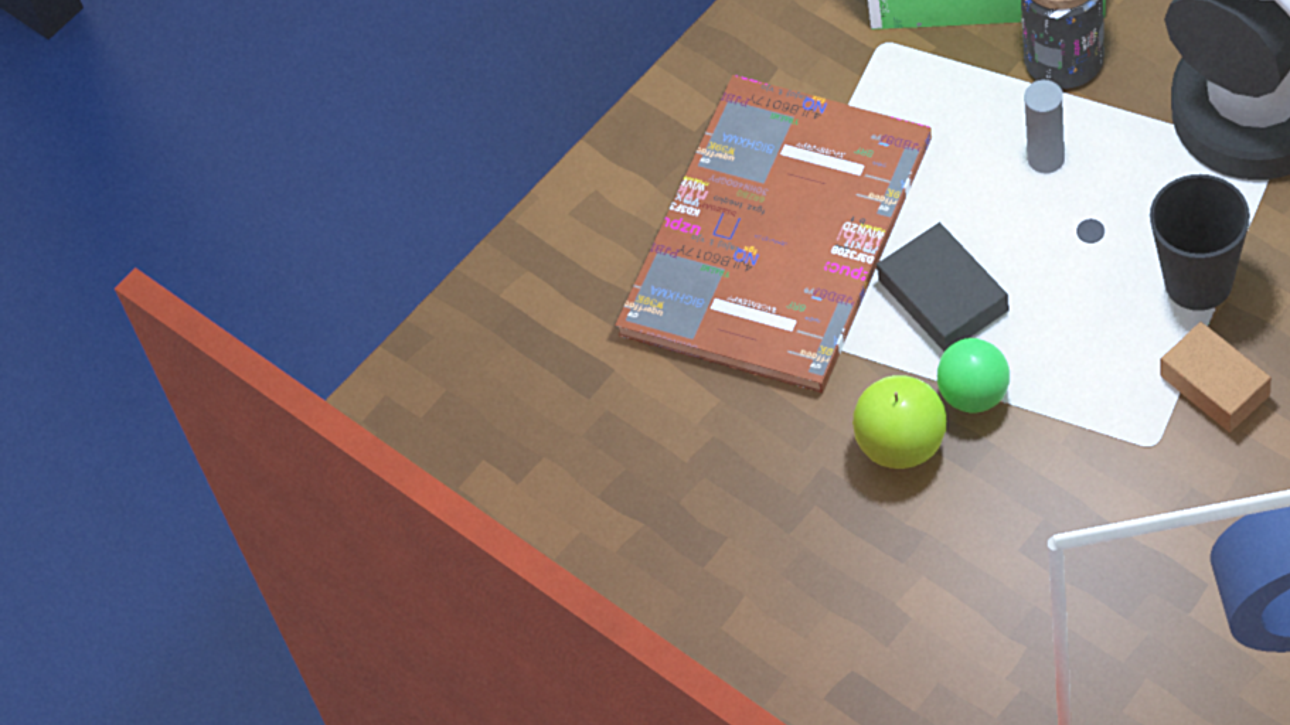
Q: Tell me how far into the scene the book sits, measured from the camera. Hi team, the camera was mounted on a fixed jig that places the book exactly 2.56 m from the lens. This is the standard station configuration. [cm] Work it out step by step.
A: Distance = 256.0 cm, as given
Answer: 256.0 cm
